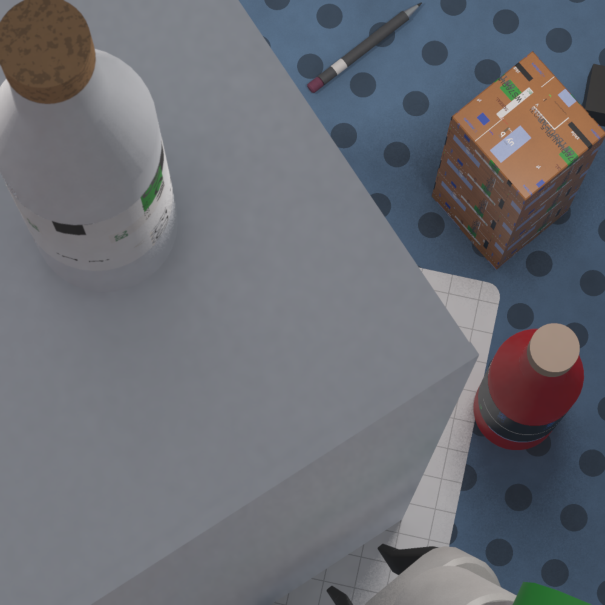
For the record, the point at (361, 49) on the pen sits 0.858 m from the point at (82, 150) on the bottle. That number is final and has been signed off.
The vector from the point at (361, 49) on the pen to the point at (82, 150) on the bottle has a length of 0.858 m.
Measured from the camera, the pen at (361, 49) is 1.567 m away.
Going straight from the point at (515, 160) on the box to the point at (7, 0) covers 0.508 m.
